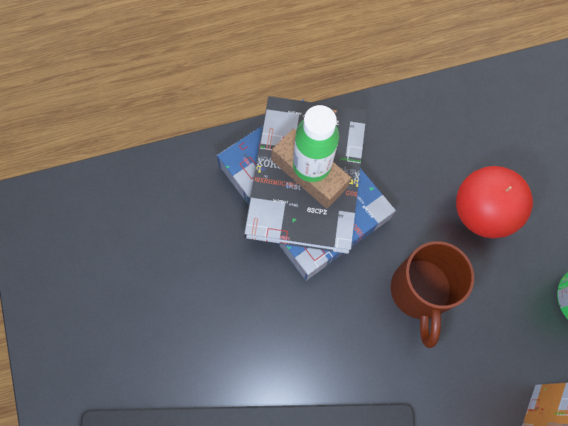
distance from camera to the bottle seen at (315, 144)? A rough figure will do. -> ~55 cm
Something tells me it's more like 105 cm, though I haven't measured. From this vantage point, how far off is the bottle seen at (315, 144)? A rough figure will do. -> ~55 cm
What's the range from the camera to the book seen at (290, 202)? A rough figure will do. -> ~65 cm
